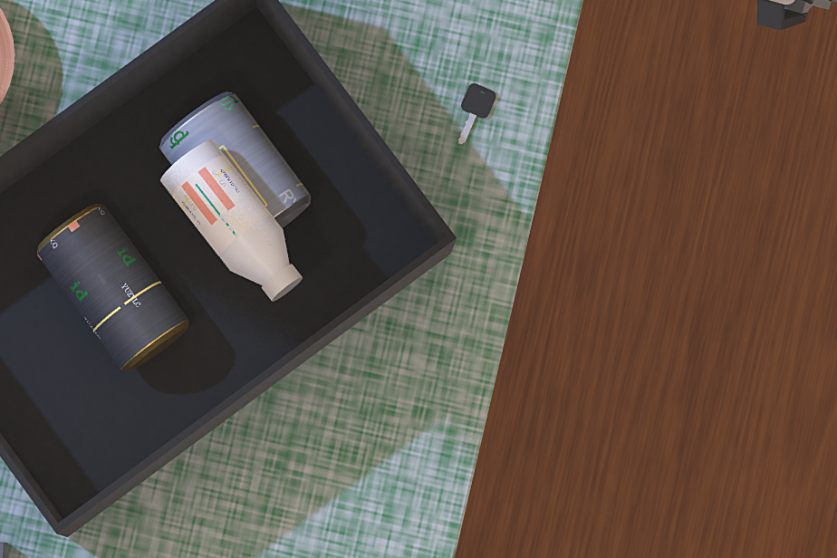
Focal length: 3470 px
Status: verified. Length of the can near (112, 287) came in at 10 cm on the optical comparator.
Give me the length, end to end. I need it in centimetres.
It's 10 centimeters long.
